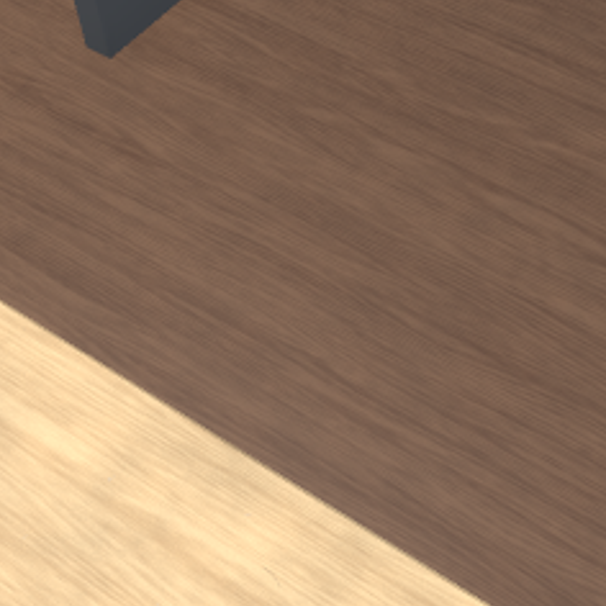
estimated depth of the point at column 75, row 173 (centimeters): 161
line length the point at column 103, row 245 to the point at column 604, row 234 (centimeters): 59
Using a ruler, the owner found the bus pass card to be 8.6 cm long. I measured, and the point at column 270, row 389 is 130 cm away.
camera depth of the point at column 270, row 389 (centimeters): 130
